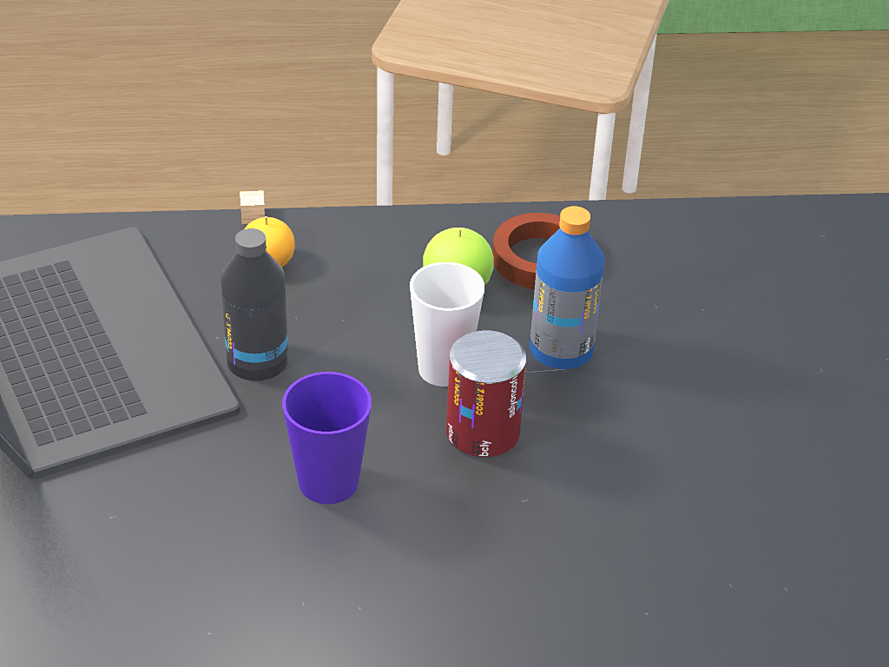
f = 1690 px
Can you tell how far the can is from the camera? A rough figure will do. 1.6m
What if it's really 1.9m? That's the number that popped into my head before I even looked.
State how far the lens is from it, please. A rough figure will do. 1.6m
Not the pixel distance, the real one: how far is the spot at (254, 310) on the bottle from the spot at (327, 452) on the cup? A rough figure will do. 0.2m
